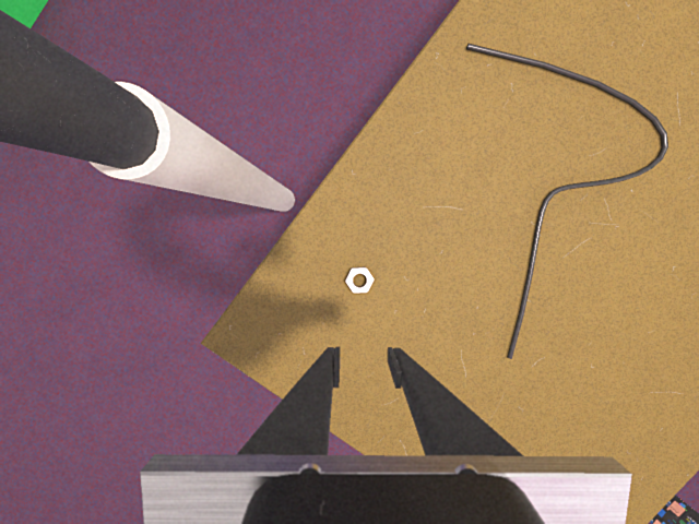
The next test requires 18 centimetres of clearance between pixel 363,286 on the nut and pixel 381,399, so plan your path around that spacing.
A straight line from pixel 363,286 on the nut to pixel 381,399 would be 14 centimetres long.
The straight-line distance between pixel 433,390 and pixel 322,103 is 123.3 centimetres.
